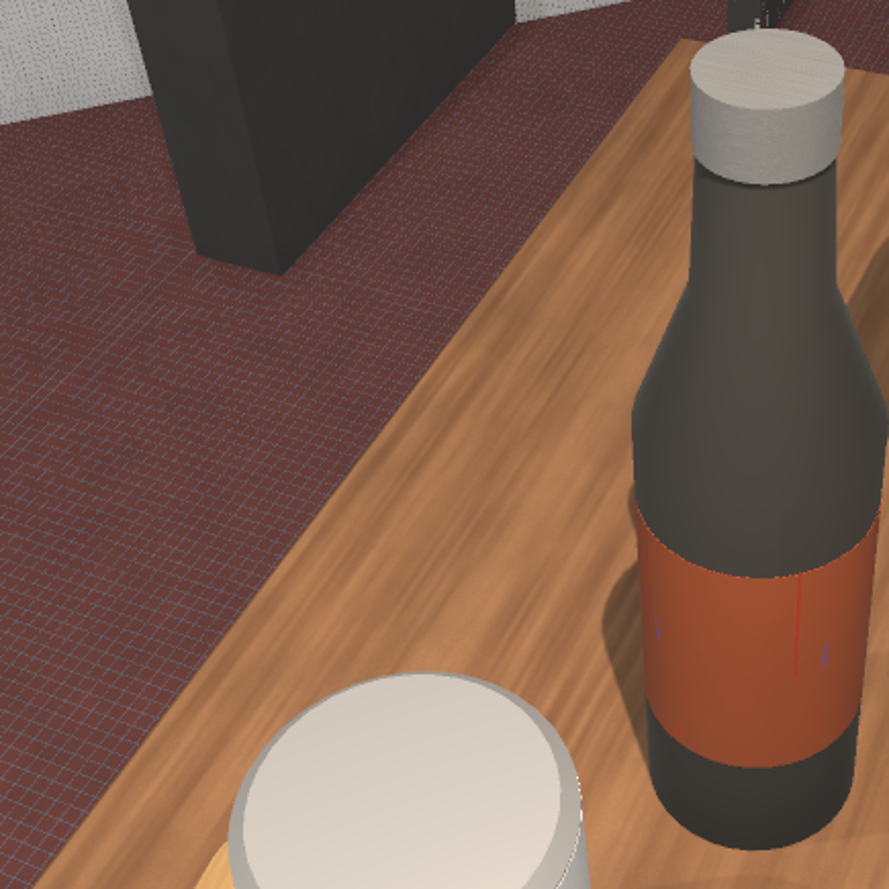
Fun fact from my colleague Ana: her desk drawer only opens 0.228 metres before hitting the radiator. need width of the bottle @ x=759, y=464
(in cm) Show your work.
Distance from the camera ≈ 36.4 cm
Endpoints: (632, 439), (885, 439)
Apparent size = 885 − 632 = 253 px
Focal length ≈ 1600 px
Physical size = distance from the camera × apparent size / focal length = 36.4 × 253 / 1600 = 5.8 cm
